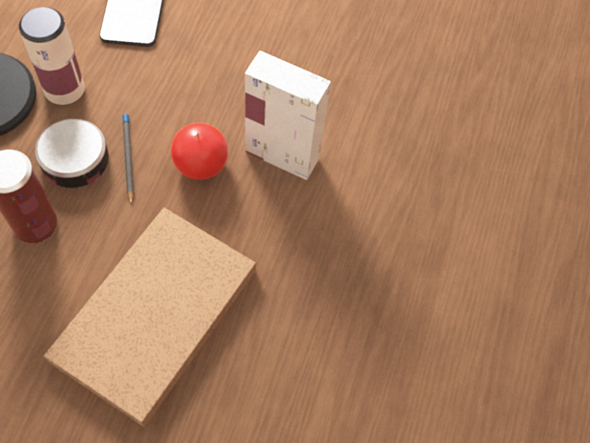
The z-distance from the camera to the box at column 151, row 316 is 872 mm.
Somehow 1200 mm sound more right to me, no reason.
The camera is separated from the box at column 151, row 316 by 872 mm.
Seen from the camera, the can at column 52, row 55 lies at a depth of 927 mm.
